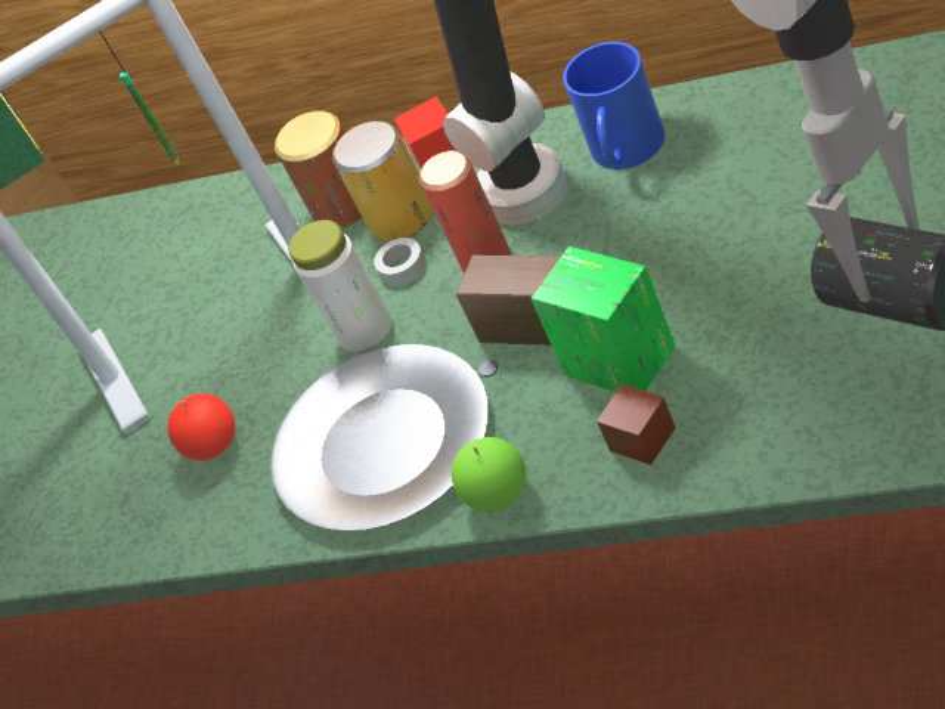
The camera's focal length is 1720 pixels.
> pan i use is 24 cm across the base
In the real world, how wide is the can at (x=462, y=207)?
approx. 5 cm
